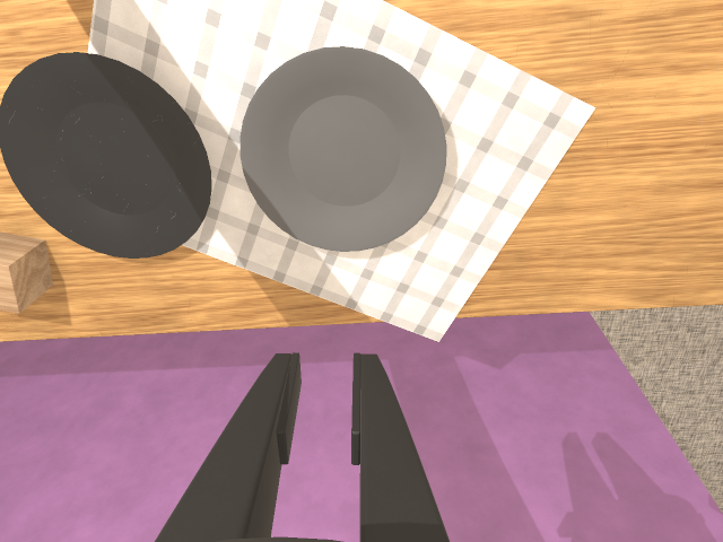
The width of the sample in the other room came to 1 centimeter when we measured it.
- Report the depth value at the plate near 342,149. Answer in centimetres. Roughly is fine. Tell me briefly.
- Looks like 40 centimeters.
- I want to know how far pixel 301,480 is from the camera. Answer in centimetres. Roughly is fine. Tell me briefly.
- About 71 centimeters from the camera.
